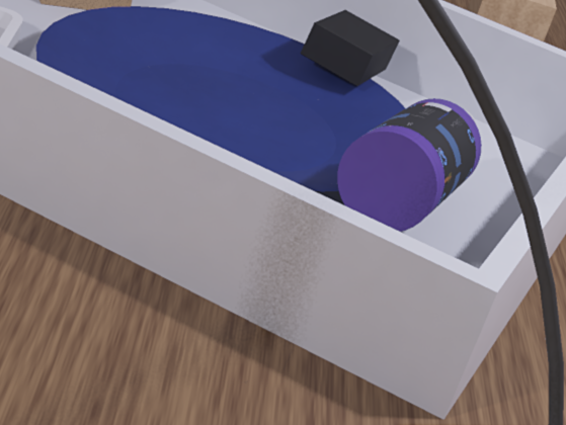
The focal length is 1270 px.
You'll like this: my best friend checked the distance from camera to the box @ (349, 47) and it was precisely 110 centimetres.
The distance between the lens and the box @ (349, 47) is 110 centimetres.
